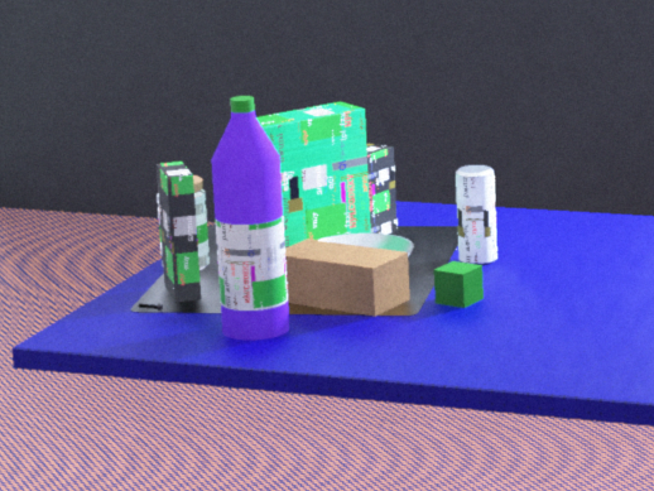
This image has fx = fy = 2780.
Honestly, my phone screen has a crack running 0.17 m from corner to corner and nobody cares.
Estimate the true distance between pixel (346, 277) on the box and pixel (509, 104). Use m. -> Around 3.67 m.
